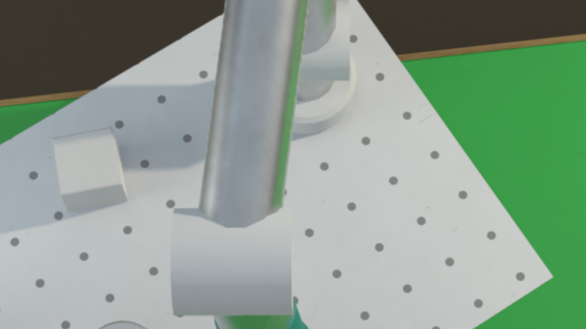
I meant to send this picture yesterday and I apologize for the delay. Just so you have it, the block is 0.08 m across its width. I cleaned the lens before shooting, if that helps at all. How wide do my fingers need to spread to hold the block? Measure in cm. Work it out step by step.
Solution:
Physical size: about 8.0 cm, as given
Answer: 8.0 cm
